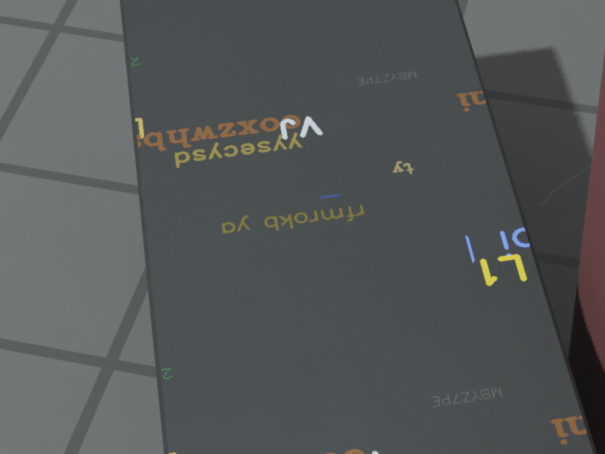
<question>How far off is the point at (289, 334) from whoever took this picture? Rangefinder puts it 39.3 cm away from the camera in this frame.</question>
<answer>39.3 cm</answer>
